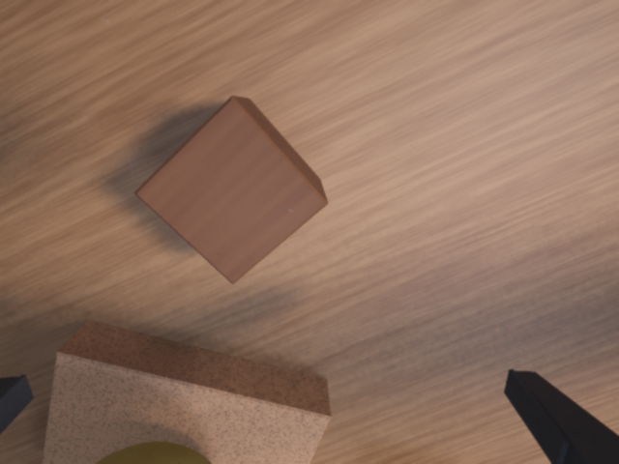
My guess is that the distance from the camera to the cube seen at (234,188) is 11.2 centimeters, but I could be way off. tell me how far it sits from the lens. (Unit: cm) about 9.8 cm
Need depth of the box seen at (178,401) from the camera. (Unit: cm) about 14 cm
